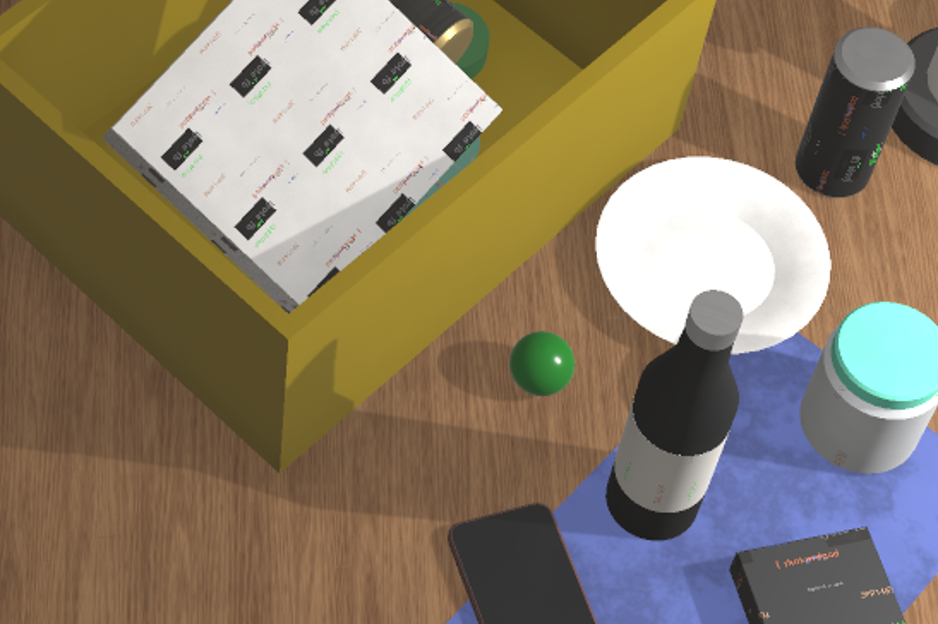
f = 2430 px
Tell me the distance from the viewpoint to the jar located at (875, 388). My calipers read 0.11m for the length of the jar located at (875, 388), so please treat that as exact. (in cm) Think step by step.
Real size ≈ 11.0 cm (from the question)
Opposite edges: (835, 465), (914, 309)
Size in pixels = √((914 − 835)² + (465 − 309)²) = 175 px
Distance from the camera = focal length × real size / size in pixels = 2430 × 11.0 / 175 = 152.7 cm
